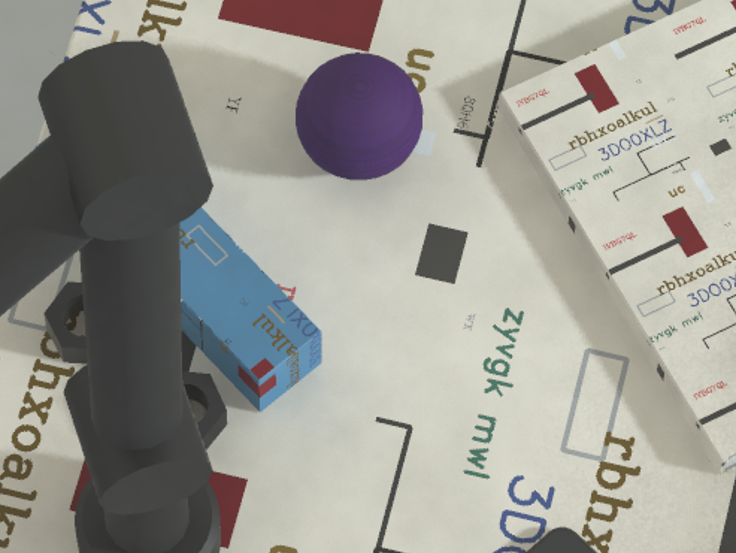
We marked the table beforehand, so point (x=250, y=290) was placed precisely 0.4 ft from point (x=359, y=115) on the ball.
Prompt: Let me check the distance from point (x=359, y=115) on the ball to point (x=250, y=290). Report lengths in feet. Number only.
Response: 0.4

